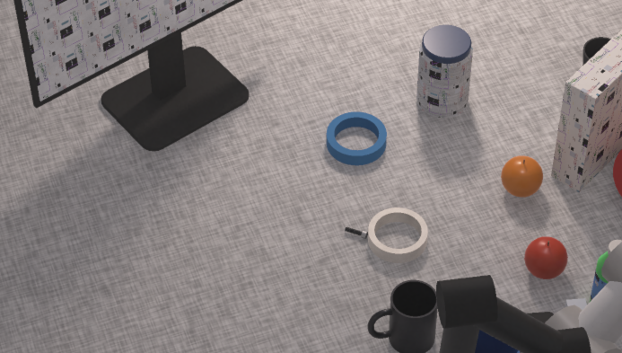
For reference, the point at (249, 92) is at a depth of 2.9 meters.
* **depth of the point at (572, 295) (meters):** 2.6
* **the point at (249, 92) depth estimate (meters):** 2.9
